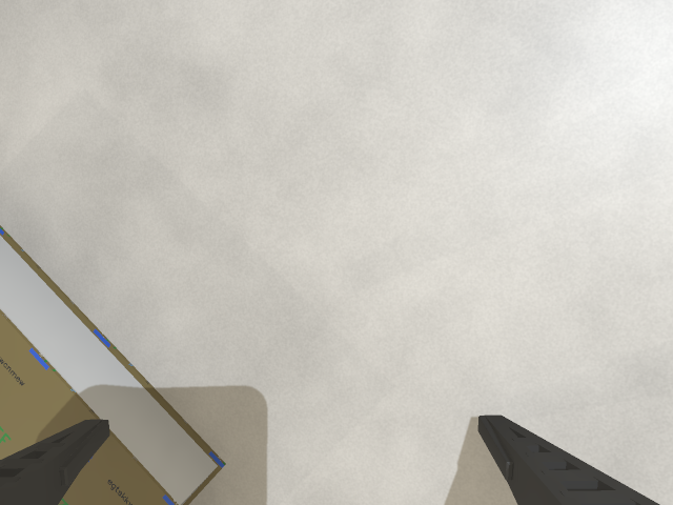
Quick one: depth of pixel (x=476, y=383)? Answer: 0.13 m
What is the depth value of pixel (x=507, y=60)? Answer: 0.123 m
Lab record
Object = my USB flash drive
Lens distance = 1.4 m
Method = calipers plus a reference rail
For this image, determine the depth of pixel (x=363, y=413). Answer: 0.139 m
